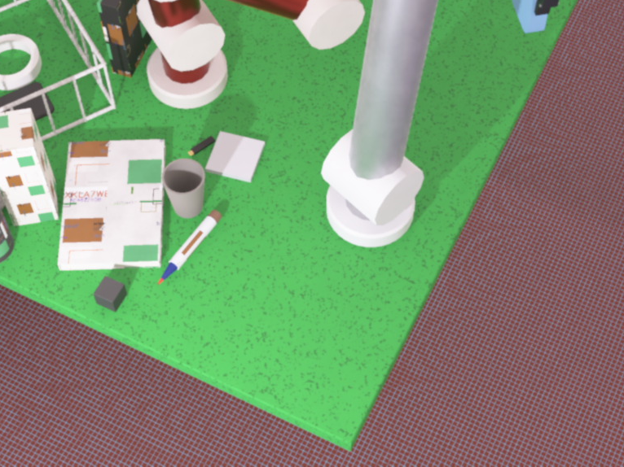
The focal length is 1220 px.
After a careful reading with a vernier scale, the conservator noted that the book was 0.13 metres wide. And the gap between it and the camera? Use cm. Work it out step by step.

Physical size ≈ 13.0 cm (as stated)
Opposite edges: (63, 202), (162, 206)
Apparent size = sqrt((162 - 63)^2 + (206 - 202)^2) = 99 px
Depth = focal length * physical size / apparent size = 1220 * 13.0 / 99 = 160.2 cm
